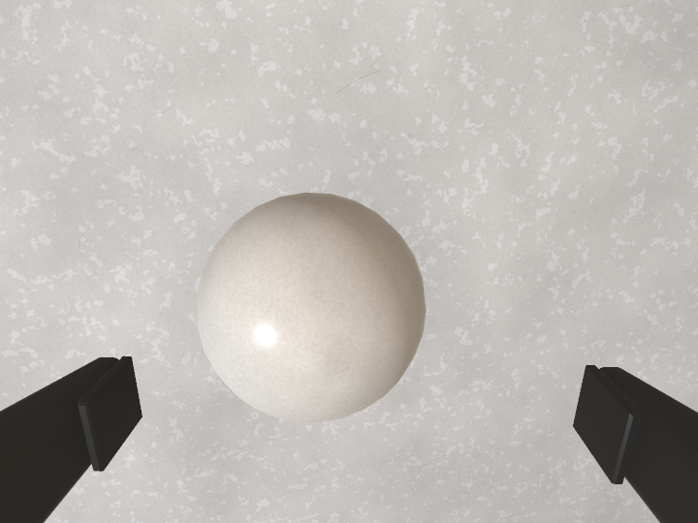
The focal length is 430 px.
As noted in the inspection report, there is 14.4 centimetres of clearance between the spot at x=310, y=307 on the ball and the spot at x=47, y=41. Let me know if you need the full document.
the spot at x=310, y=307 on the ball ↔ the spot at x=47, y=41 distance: 14.4 centimetres
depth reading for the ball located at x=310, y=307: 11.7 centimetres
